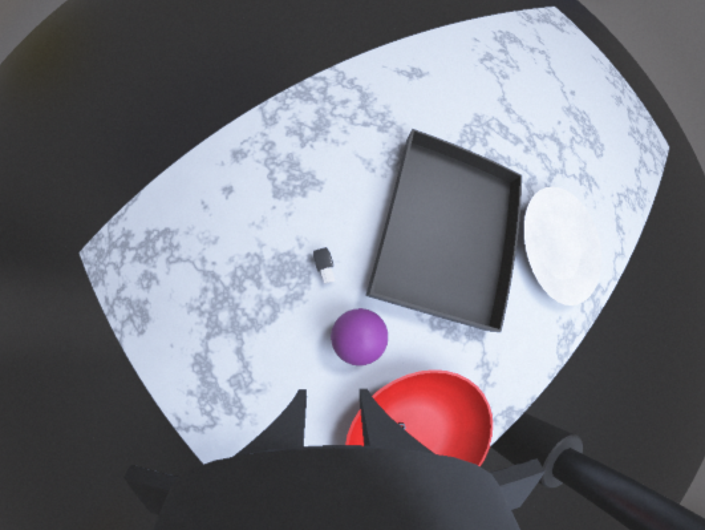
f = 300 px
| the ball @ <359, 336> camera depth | 26 centimetres |
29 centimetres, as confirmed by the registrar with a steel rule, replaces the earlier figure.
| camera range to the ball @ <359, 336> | 29 centimetres |
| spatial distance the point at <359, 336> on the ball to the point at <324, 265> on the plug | 10 centimetres |
